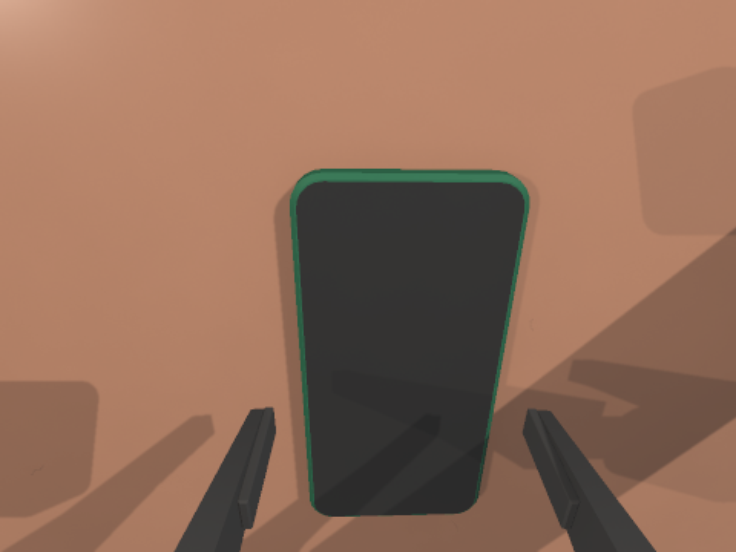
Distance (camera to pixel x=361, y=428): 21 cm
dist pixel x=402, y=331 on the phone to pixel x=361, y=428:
6 cm
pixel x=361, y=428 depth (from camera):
21 cm
